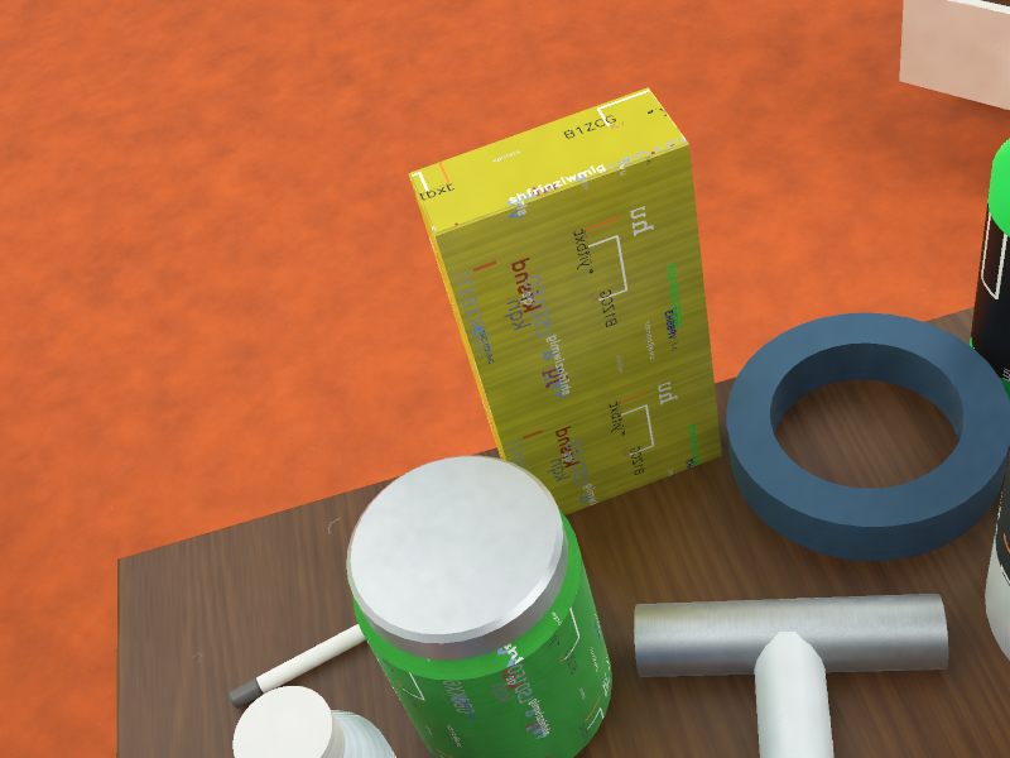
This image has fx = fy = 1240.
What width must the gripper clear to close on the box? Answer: around 9.1 centimetres
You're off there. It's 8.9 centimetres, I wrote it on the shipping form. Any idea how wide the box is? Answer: 8.9 centimetres
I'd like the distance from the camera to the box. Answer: around 43 centimetres
